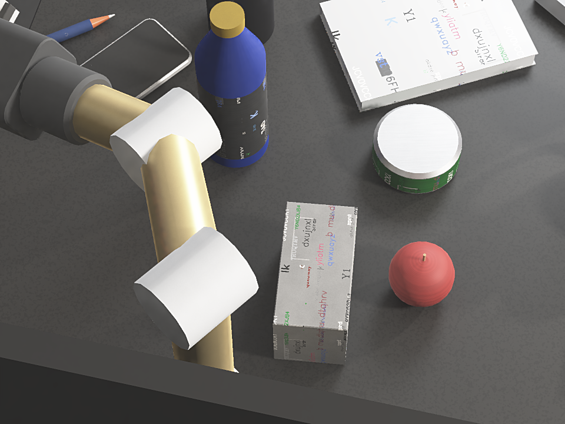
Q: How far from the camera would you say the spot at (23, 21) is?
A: 2.29 meters
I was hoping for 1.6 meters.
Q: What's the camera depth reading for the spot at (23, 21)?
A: 2.29 meters
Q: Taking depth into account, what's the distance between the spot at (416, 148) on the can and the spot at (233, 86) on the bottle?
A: 0.2 meters
